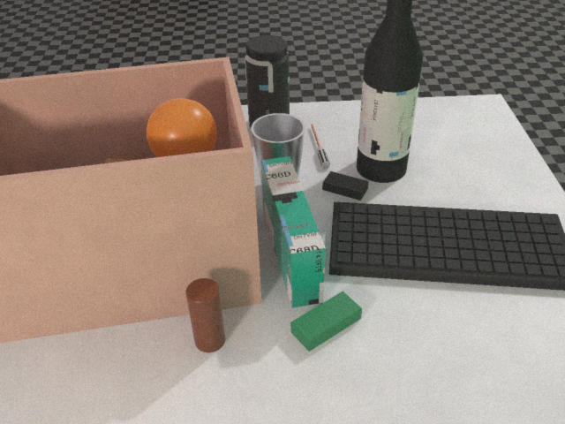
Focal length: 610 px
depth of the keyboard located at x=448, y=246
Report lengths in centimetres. 76.4 centimetres
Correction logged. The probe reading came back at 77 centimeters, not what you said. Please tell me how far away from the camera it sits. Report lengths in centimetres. 77 centimetres
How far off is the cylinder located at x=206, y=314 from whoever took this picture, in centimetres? 62.9 centimetres
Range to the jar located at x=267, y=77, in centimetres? 92.3 centimetres
